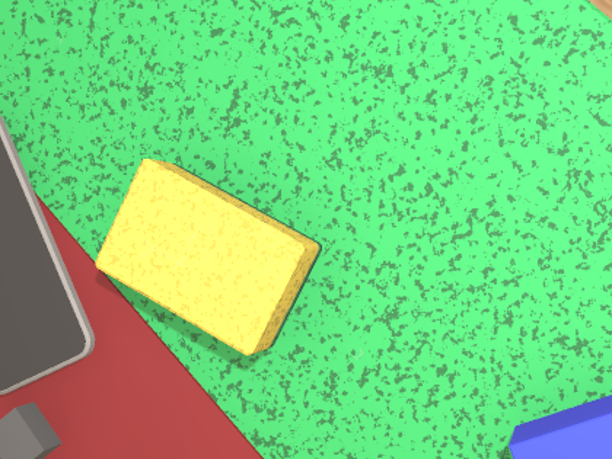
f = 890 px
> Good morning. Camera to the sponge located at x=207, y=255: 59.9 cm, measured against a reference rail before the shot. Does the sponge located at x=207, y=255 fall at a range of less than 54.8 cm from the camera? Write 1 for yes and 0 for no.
0
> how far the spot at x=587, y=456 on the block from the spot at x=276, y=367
approximately 22.7 cm
